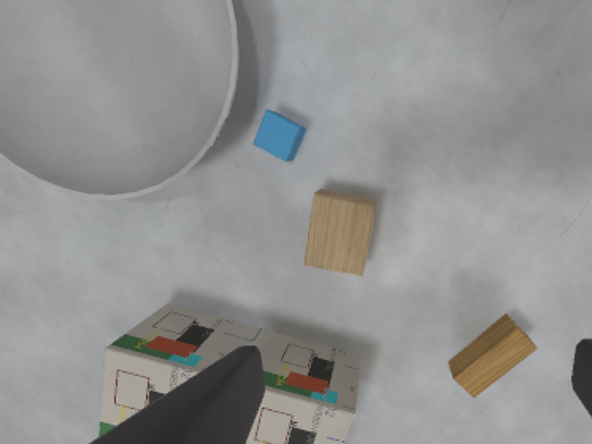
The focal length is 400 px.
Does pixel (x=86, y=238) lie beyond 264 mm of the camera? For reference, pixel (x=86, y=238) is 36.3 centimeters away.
Yep
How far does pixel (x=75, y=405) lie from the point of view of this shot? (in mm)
The camera is 401 mm from pixel (x=75, y=405).
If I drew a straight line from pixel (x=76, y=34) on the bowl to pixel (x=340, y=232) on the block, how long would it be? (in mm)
227 mm
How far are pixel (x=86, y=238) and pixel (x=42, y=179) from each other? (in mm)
Straight line: 80 mm.
